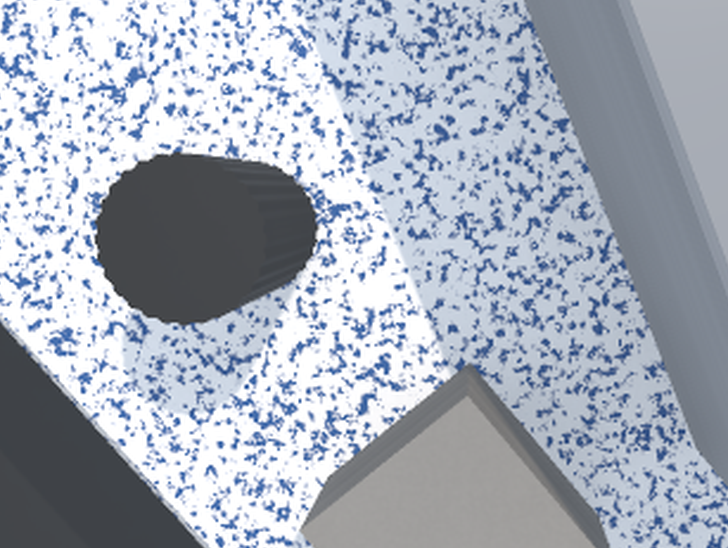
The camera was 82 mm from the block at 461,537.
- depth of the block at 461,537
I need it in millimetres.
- 82 mm.
